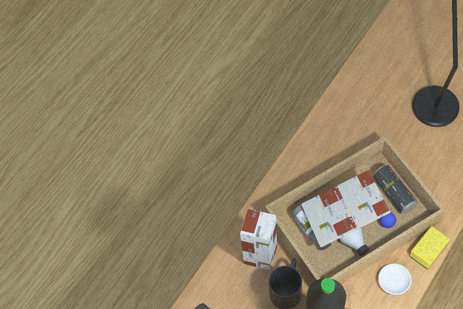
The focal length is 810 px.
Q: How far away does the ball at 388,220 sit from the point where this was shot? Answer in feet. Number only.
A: 6.9
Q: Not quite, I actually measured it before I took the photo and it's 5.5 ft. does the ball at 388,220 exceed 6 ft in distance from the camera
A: no
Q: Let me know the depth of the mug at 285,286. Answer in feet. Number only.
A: 5.4
